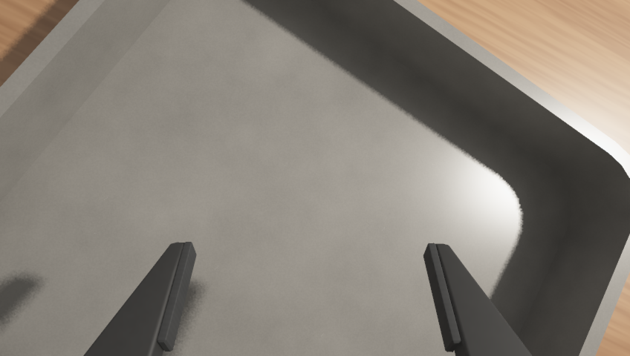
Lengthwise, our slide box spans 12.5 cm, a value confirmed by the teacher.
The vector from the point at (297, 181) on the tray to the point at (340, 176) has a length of 2.3 cm.
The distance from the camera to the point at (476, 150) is 21.5 cm.
